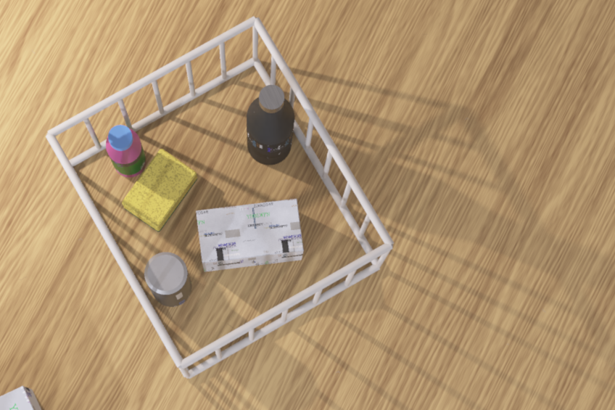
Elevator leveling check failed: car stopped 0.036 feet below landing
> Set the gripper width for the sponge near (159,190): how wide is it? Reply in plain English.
Around 0.2 feet, I'd say.
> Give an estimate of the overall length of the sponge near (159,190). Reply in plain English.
0.3 feet end to end.
